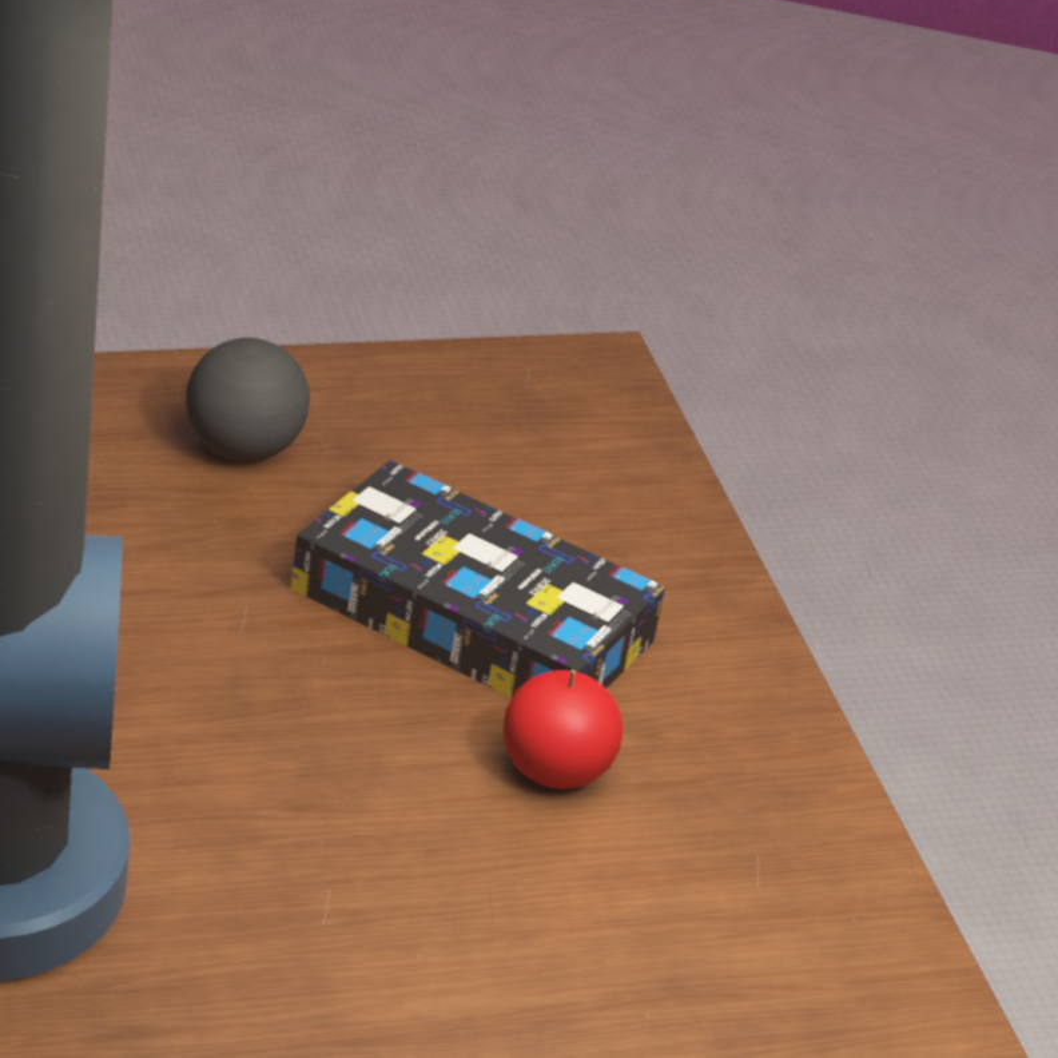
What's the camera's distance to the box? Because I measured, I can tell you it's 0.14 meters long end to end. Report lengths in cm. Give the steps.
Actual span = 14.0 cm (from the question)
Endpoints: (318, 517), (631, 662)
Apparent span = sqrt((631 - 318)^2 + (662 - 517)^2) = 345 px
Focal length ≈ 2850 px
Distance from the camera = focal length * actual span / apparent span = 2850 * 14.0 / 345 = 115.7 cm
